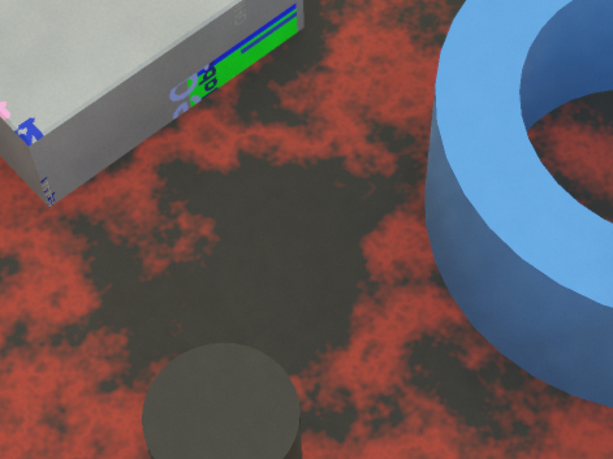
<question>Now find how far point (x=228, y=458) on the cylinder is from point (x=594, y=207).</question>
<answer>Roughly 13.9cm.</answer>
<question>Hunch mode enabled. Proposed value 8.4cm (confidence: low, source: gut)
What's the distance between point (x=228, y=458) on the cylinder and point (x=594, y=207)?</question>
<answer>Roughly 13.9cm.</answer>
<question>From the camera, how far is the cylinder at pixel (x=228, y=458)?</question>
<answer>Roughly 28.2cm.</answer>
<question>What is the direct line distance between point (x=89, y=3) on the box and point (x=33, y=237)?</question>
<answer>Roughly 6.1cm.</answer>
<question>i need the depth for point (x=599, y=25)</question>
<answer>Roughly 36.7cm.</answer>
